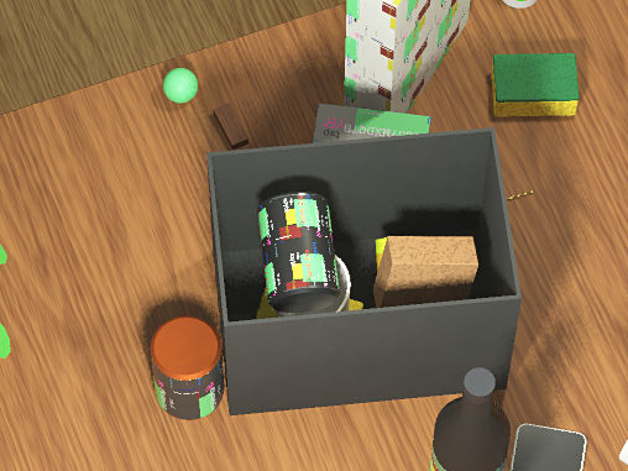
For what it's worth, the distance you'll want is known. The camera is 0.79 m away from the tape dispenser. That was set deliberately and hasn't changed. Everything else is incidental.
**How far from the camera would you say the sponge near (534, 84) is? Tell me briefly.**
2.93 m, roughly.

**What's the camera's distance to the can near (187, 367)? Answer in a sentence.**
Its depth is about 2.69 m.

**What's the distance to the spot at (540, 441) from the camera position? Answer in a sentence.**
The spot at (540, 441) sits about 2.76 m away.

